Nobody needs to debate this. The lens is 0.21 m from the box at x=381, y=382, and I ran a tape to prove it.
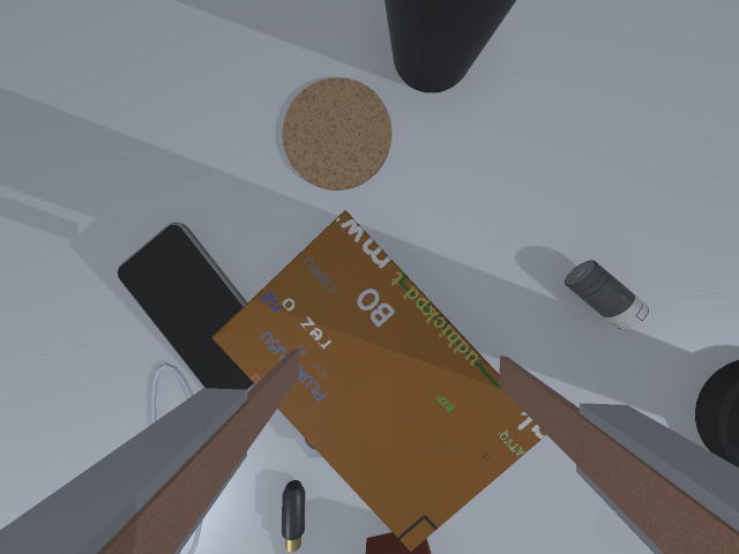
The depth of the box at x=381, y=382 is 0.21 m.
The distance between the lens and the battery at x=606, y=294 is 0.277 m.
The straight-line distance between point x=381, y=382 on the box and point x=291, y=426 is 0.17 m.
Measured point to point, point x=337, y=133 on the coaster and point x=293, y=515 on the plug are 0.381 m apart.
